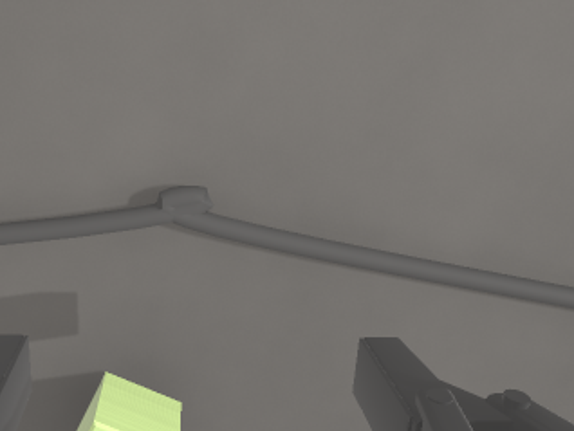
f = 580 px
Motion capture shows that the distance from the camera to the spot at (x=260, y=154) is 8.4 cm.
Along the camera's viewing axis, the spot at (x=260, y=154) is 8.4 cm out.
